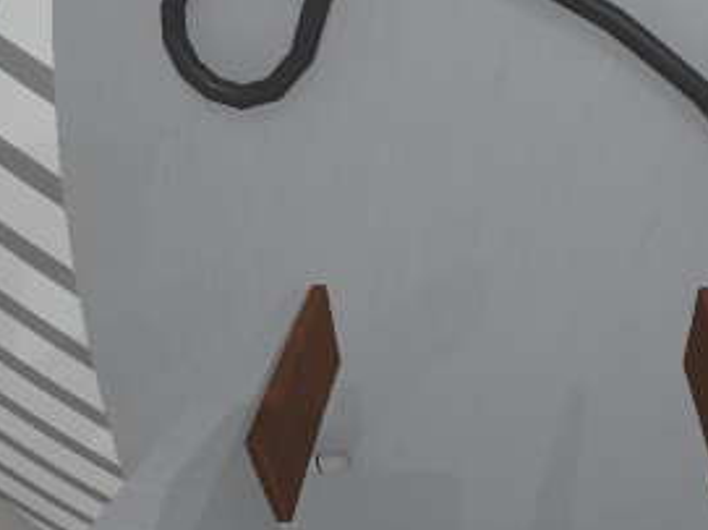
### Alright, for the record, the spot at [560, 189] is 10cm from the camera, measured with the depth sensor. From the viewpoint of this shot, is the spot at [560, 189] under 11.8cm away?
yes

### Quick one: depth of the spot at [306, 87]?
10cm

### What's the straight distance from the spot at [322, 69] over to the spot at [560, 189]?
4.3cm

